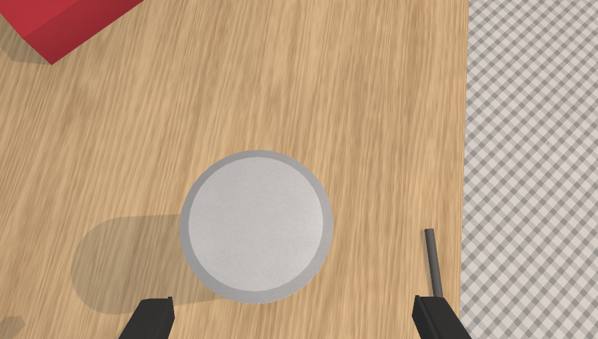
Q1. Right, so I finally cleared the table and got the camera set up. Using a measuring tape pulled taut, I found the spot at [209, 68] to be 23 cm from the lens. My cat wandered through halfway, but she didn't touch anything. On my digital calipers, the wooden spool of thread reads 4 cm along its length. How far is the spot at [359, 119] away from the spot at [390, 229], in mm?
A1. around 64 millimetres

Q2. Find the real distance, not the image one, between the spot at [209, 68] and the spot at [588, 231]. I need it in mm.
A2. around 230 millimetres

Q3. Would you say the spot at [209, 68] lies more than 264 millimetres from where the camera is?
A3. no

